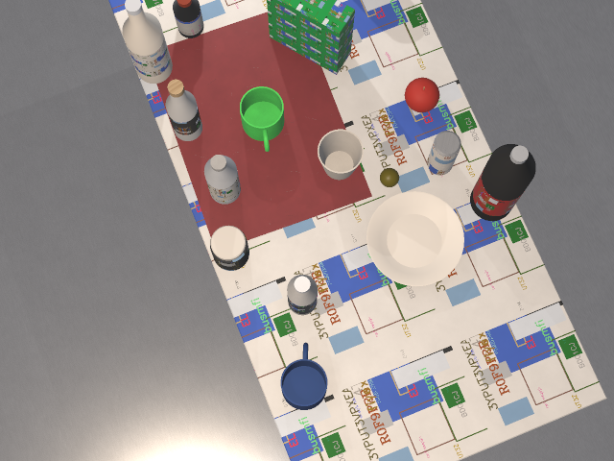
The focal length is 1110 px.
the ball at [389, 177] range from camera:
2.24 m.
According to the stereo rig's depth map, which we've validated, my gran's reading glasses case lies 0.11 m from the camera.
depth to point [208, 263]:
3.04 m.
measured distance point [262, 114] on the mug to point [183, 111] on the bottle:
0.22 m.
